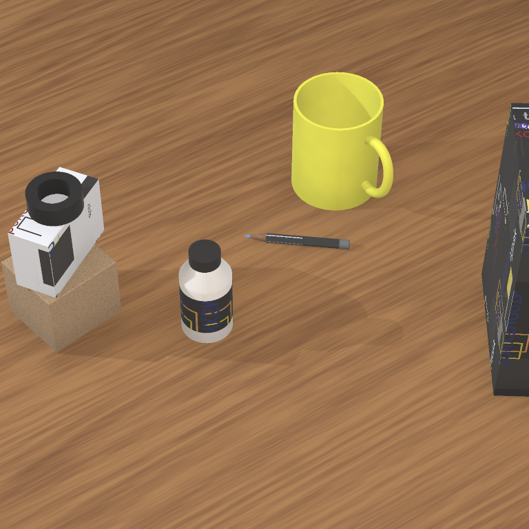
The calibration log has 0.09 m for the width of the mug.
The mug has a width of 0.09 m.
